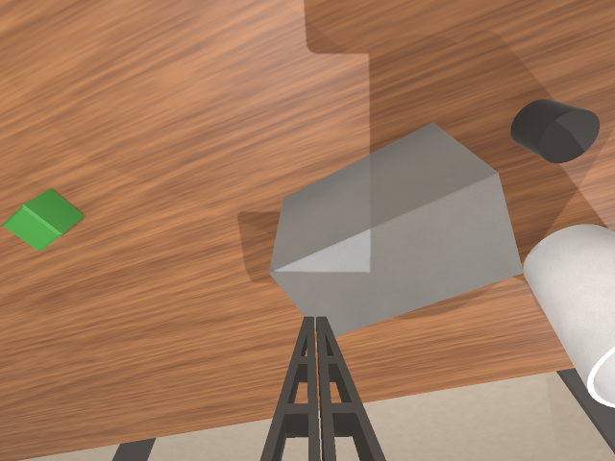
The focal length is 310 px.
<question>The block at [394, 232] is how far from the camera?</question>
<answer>Looks like 0.133 m.</answer>
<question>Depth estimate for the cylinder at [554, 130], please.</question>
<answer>Maybe 0.157 m.</answer>
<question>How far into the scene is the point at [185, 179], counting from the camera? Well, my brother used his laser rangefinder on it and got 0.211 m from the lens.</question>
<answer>I'll go with the given 0.211 m.</answer>
